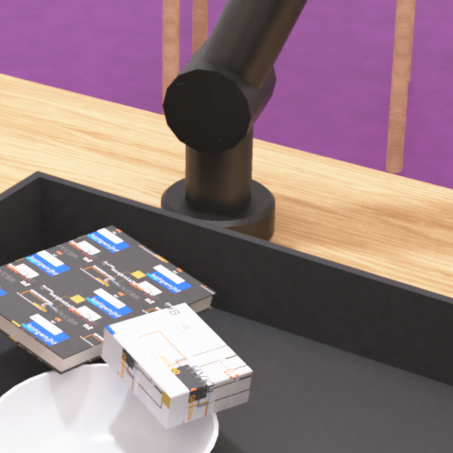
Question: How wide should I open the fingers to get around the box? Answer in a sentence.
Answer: My estimate is 0.09 m.

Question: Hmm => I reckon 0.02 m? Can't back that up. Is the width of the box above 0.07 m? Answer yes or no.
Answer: yes

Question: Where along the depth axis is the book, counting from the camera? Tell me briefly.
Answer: About 1.47 m from the camera.

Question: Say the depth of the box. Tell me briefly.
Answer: Around 1.36 m.

